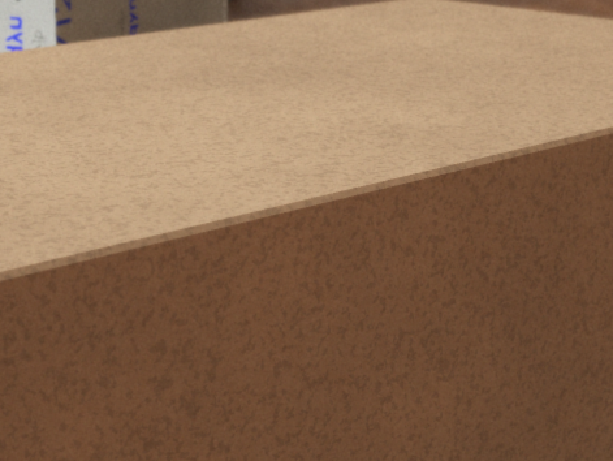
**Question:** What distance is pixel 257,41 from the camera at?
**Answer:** 339 mm

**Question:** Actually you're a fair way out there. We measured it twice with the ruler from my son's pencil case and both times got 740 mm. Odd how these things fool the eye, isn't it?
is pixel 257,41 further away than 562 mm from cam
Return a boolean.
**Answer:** True

